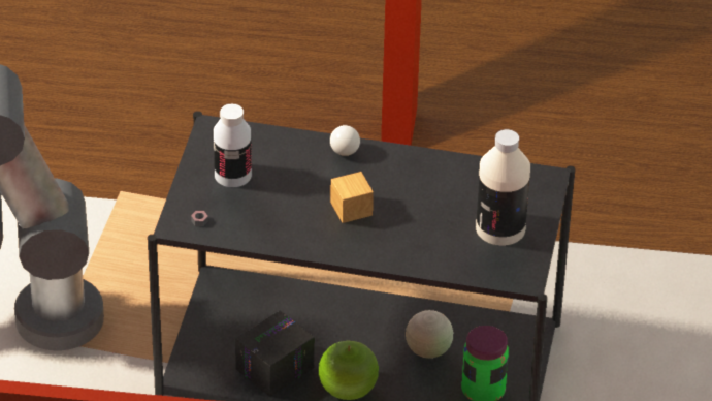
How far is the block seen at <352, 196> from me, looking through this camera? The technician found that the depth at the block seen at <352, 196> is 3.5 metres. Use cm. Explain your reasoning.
Depth ≈ 350.0 cm, as given
Answer: 350.0 cm
